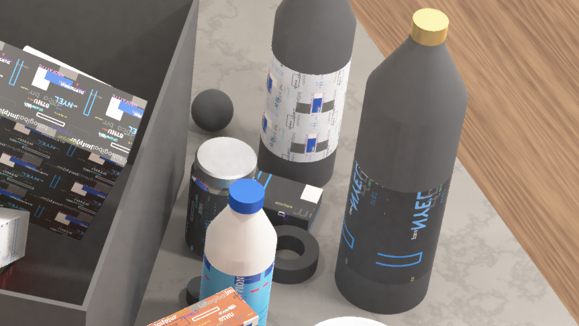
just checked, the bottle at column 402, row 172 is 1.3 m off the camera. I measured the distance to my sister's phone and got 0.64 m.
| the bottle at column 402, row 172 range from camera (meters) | 1.3 |
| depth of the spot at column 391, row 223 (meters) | 1.3 |
